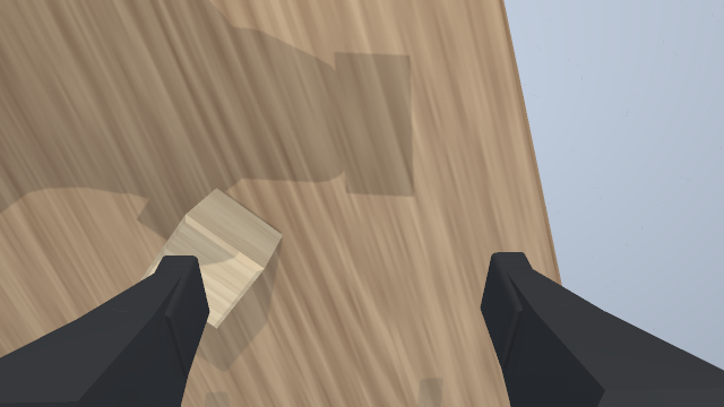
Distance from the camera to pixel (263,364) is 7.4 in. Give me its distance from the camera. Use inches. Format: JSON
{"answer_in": 7.4}

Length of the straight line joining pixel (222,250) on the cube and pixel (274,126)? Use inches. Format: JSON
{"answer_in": 1.8}

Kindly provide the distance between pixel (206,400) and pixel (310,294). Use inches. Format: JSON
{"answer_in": 2.9}

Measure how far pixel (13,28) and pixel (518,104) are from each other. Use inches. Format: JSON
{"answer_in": 6.6}

